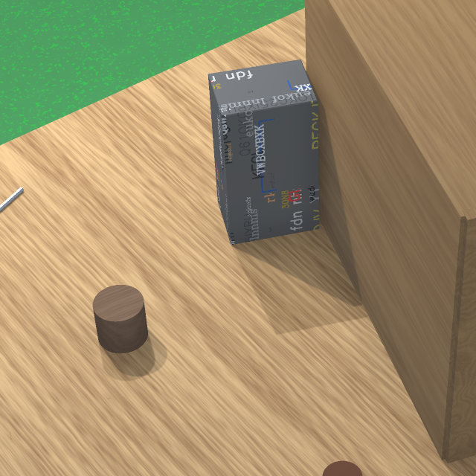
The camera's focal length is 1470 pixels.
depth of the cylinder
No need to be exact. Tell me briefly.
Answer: 136 centimeters or so.
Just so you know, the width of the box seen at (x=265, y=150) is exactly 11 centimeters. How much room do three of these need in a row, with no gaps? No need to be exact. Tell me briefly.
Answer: That would be 33 centimeters.
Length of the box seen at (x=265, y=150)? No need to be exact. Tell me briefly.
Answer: 19 centimeters.
